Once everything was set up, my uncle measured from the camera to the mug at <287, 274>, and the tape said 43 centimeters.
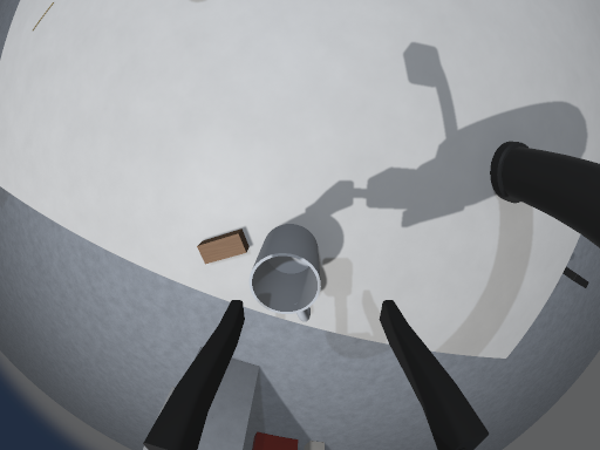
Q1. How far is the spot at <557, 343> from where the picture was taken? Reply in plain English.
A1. The z-distance from the camera to the spot at <557, 343> is 158 centimeters.

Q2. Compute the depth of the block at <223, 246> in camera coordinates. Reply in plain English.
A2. The camera is separated from the block at <223, 246> by 40 centimeters.

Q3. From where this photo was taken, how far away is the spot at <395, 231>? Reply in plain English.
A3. The spot at <395, 231> is at a depth of 41 centimeters.

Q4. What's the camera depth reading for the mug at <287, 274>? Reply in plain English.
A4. Measured from the camera, the mug at <287, 274> is 43 centimeters away.

